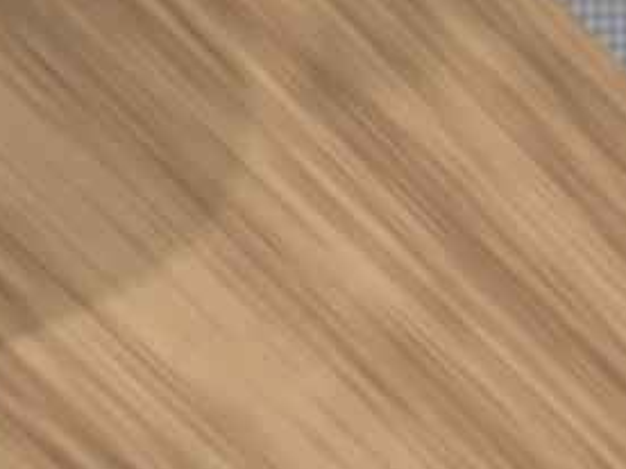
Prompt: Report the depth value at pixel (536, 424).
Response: 38.5 cm.

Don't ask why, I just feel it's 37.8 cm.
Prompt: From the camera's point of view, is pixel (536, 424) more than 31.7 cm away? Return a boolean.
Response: True

